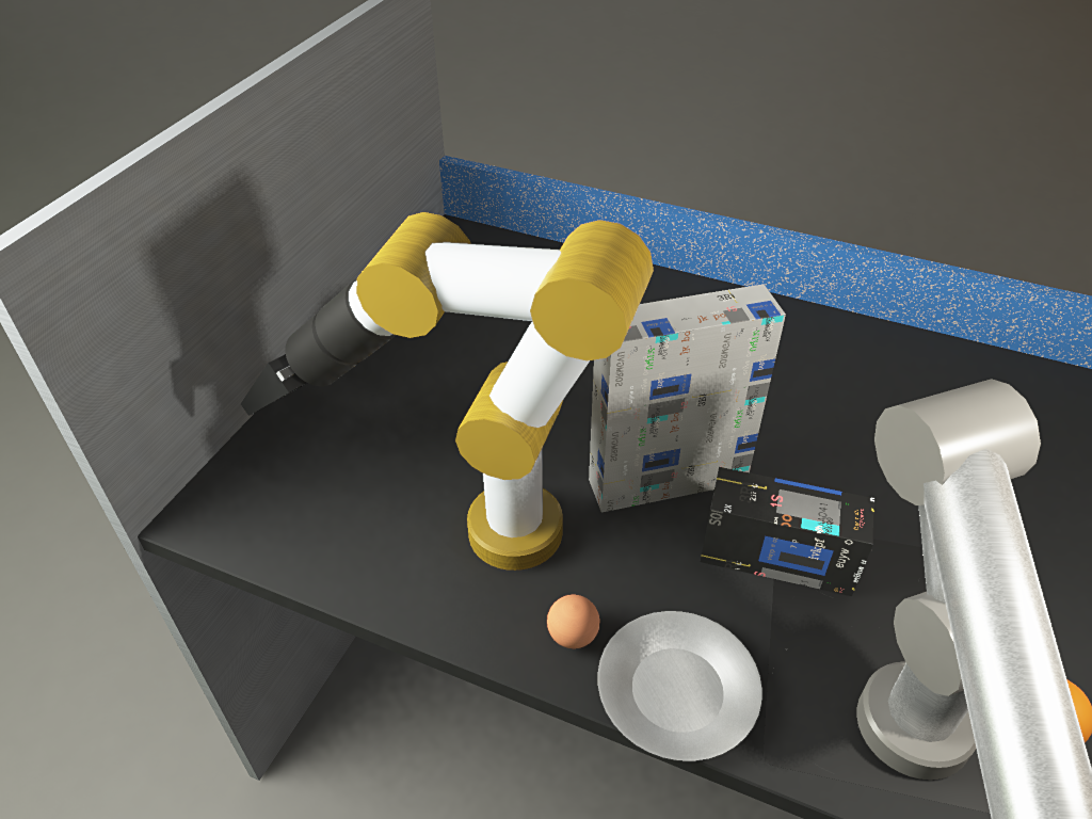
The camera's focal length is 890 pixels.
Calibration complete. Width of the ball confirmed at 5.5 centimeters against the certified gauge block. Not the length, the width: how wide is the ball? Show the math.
True size ≈ 5.5 cm (your figure)
Answer: 5.5 cm
